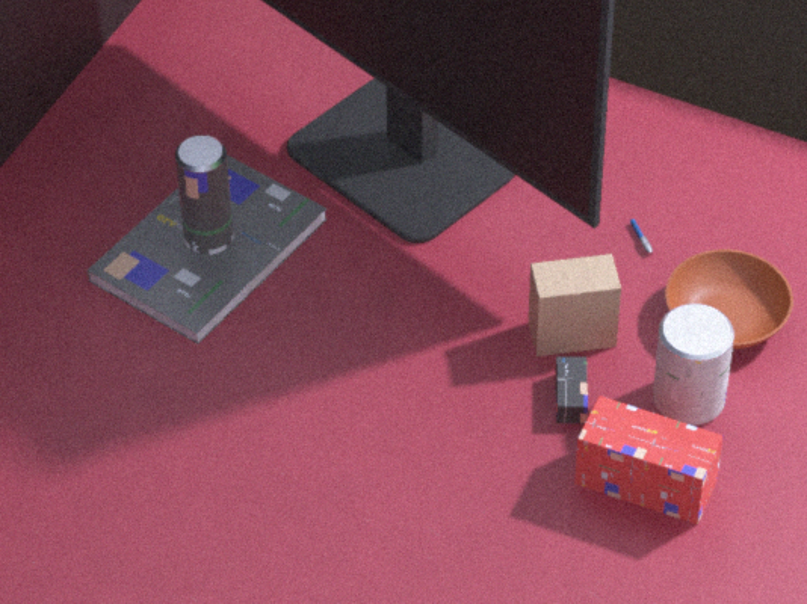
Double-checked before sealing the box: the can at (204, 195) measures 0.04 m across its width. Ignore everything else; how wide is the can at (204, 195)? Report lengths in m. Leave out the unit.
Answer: 0.04
